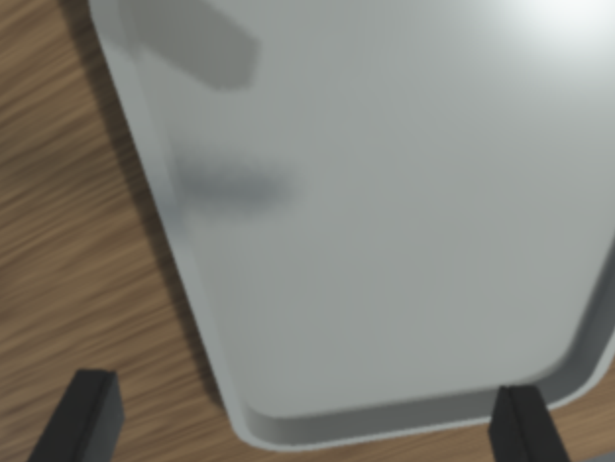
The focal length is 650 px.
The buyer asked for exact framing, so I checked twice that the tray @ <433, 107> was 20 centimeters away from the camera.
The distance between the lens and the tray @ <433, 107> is 20 centimeters.
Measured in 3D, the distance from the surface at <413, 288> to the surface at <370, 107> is 9.5 centimeters.
